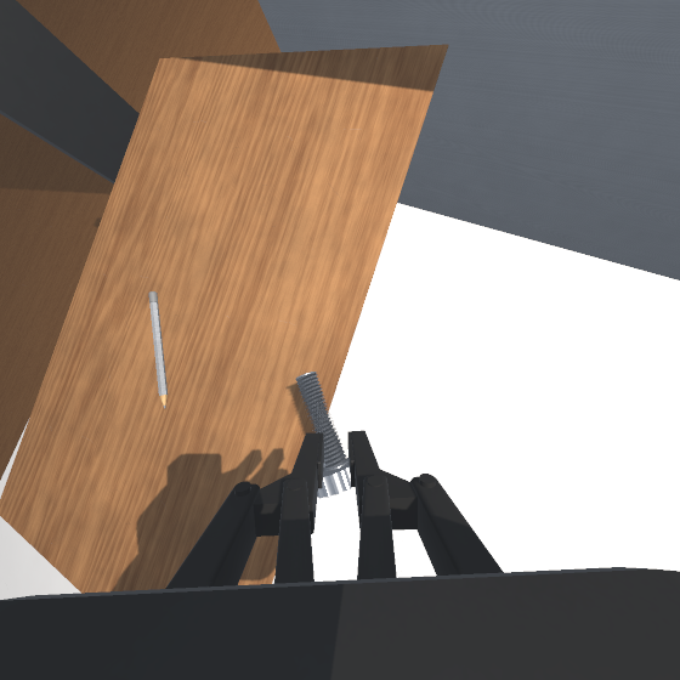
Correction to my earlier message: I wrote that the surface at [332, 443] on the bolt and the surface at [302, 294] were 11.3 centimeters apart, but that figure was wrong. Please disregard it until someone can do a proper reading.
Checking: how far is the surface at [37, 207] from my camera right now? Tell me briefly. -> It's roughly 172.7 centimeters from the lens.
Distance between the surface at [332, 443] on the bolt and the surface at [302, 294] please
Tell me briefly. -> About 14.5 centimeters, straight-line.
